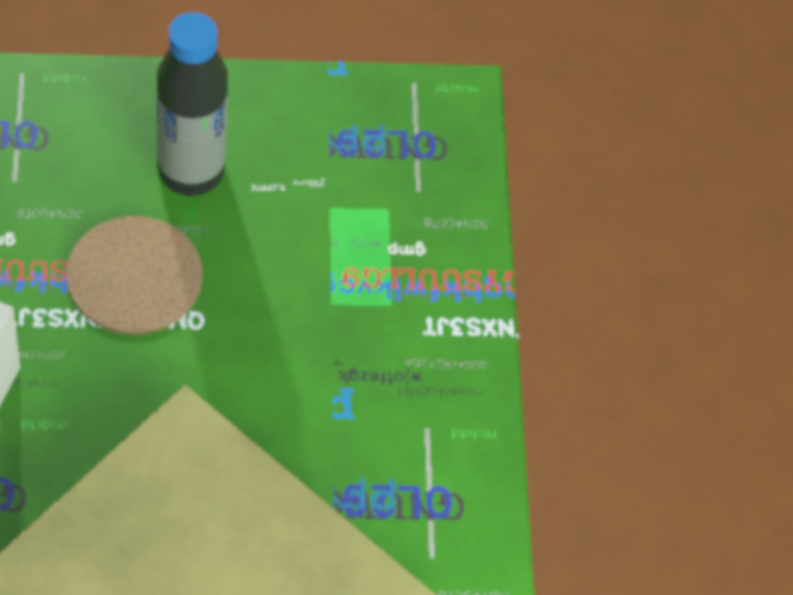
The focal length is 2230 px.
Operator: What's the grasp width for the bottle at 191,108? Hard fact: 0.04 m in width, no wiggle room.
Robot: Using the given value, 0.04 m.
